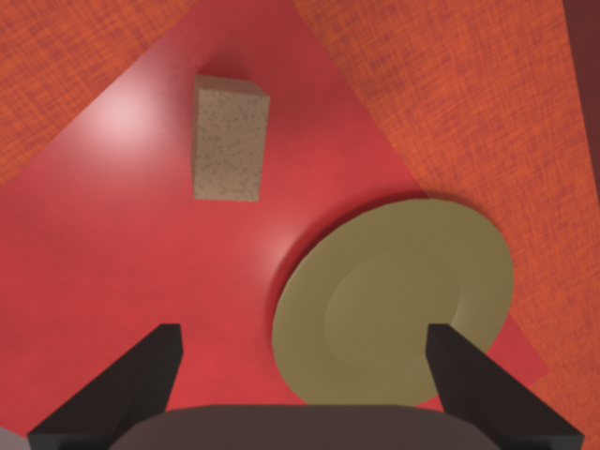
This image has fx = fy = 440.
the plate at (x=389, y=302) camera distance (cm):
44.1
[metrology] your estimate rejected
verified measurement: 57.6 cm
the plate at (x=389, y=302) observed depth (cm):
57.6
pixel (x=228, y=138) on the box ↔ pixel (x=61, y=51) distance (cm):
17.3
